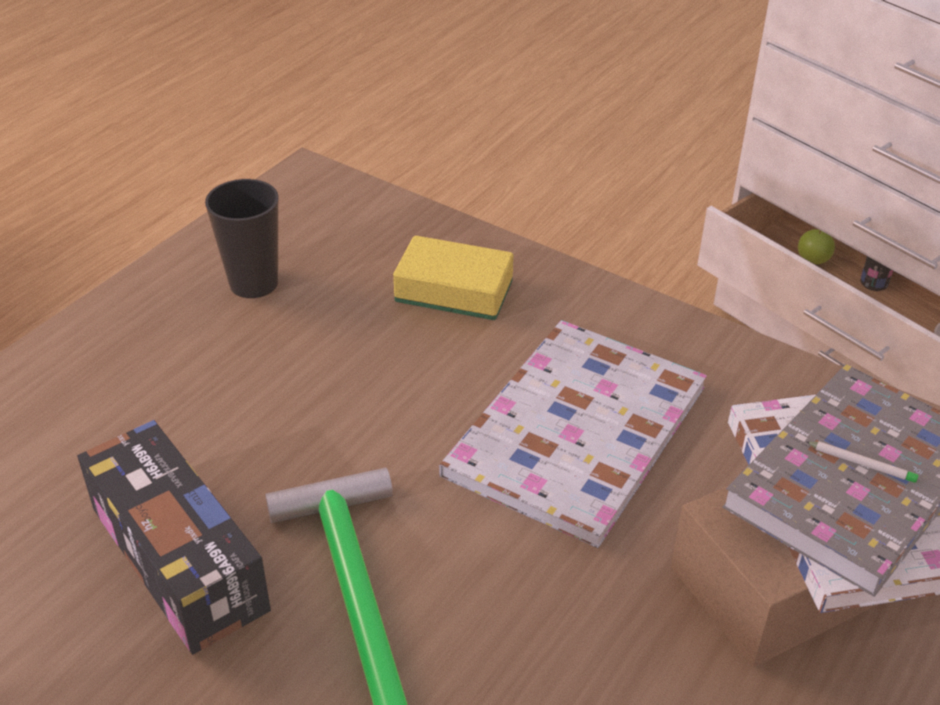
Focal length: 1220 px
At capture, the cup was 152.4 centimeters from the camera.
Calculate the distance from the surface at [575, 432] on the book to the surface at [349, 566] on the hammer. 31.7 centimeters
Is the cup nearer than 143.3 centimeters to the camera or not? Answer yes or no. No
